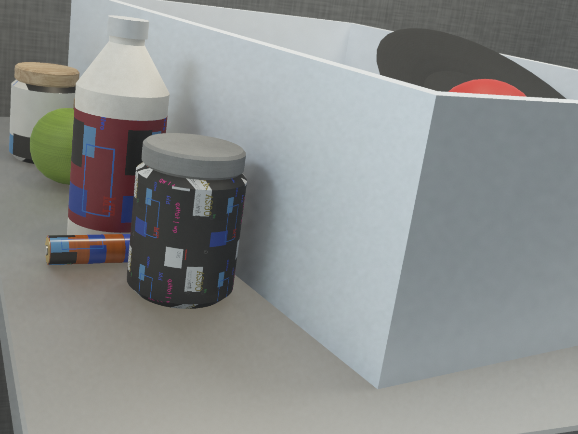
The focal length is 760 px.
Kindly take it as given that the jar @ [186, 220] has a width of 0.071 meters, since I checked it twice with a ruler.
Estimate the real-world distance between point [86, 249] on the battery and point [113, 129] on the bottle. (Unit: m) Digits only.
0.089
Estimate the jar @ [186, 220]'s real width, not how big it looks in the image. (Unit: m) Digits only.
0.071
